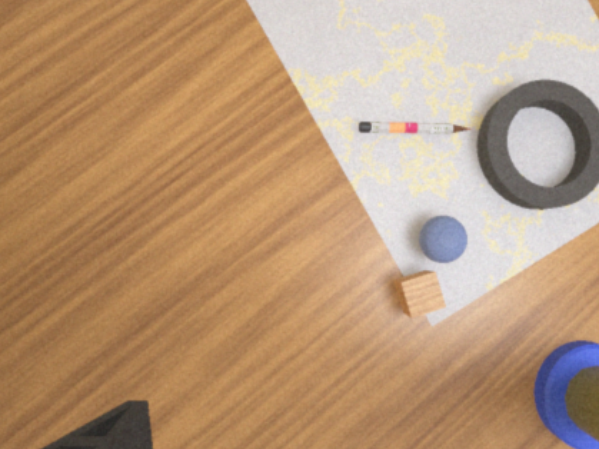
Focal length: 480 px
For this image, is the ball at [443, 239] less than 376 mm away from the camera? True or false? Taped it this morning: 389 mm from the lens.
false
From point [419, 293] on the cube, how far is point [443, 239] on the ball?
50 mm
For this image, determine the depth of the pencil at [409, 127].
425 mm
